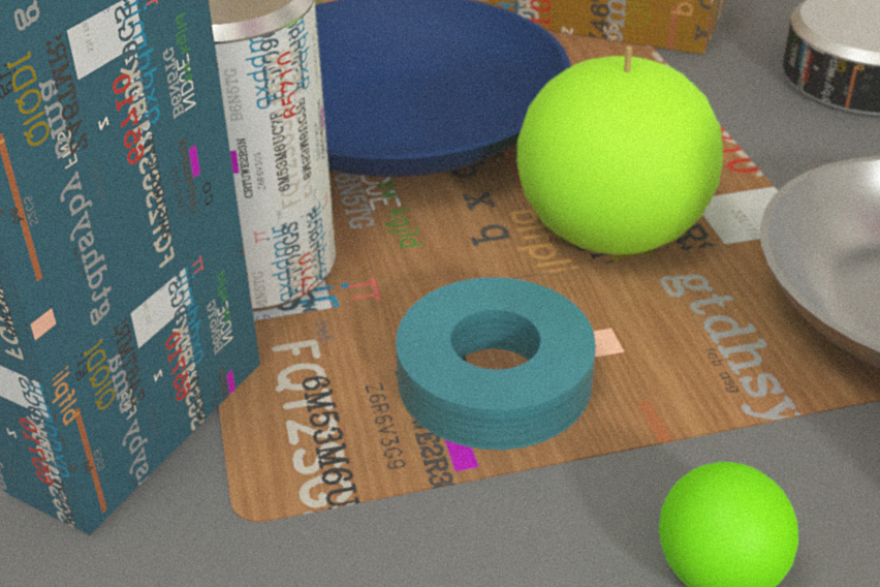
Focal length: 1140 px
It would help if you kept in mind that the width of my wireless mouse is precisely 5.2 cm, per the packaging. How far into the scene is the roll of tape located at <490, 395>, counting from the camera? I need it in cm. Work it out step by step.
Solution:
Real size ≈ 6.8 cm
Opposite edges: (397, 363), (593, 363)
Size in pixels = 593 − 397 = 196 px
Distance = focal length × real size / size in pixels = 1140 × 6.8 / 196 = 39.6 cm
